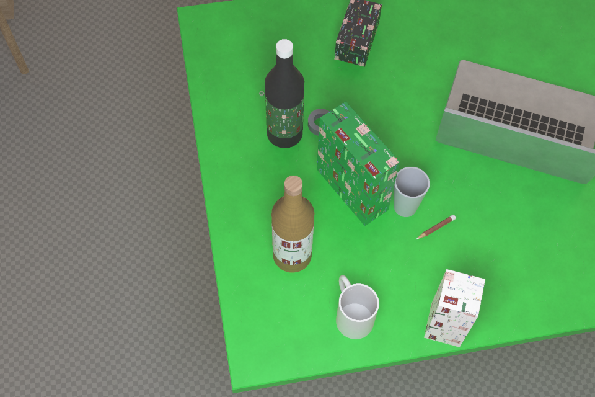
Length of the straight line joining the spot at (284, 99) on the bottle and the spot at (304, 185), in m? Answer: Roughly 0.21 m
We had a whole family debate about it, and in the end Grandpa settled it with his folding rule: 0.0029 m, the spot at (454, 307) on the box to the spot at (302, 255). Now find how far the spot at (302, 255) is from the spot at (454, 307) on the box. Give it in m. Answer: That 0.0029 m doesn't fit this picture. I'd estimate 0.31 m.
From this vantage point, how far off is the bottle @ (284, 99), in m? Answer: Roughly 1.65 m
